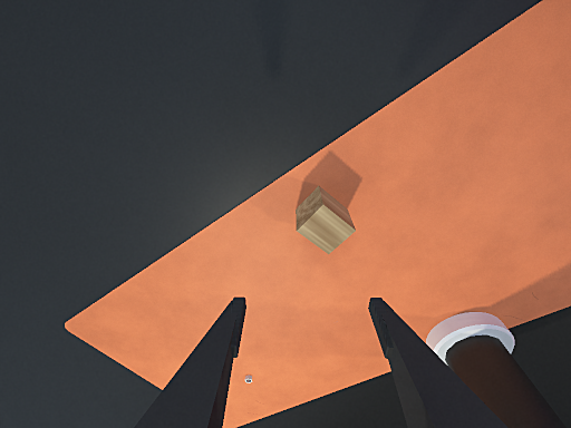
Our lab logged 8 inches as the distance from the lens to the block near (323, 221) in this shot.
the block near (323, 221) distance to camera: 8 inches
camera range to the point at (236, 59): 7 inches
